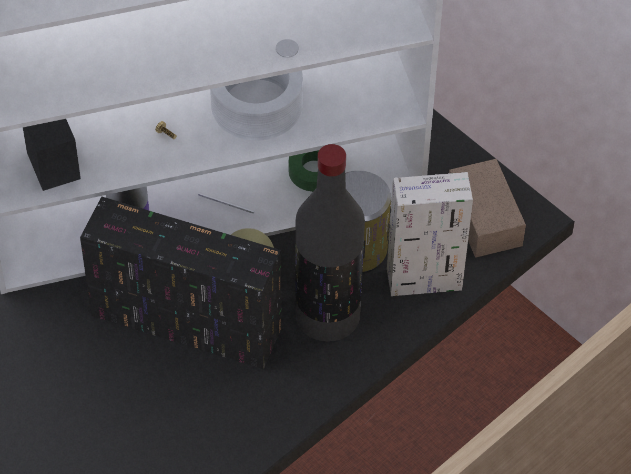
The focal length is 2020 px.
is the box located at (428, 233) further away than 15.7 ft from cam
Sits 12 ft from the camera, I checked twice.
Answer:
no
